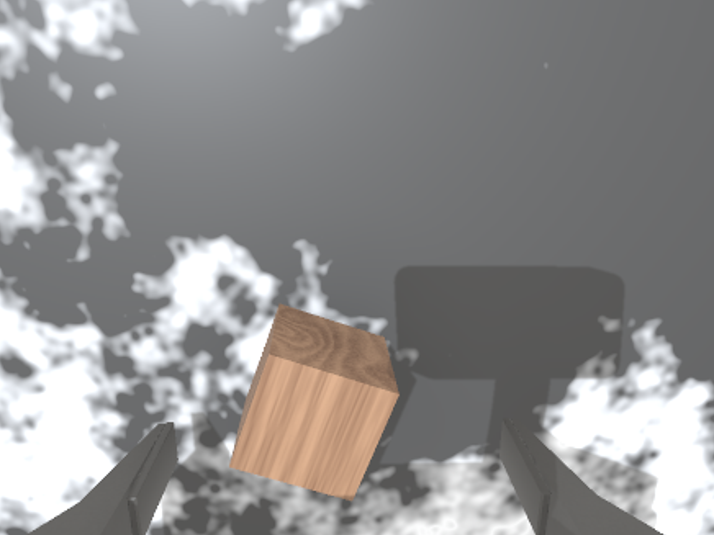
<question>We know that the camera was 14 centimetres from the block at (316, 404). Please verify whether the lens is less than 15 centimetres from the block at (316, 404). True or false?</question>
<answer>true</answer>
